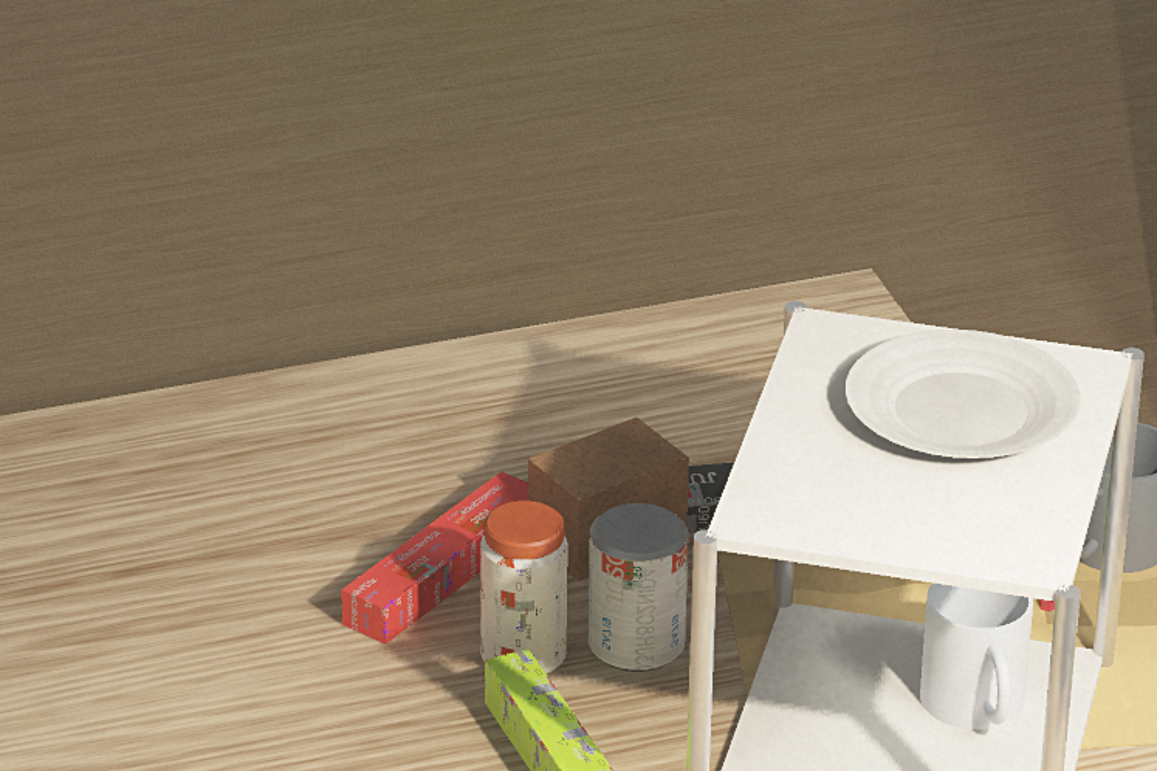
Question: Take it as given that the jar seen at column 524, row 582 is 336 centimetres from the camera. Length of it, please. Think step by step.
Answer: Depth: about 336.0 cm (your figure)
Opposite edges: (523, 502), (523, 649)
Span in pixels = 649 - 502 = 147 px
Focal length: about 4480 px
True span = depth * span in pixels / focal length = 336.0 * 147 / 4480 = 11.0 cm
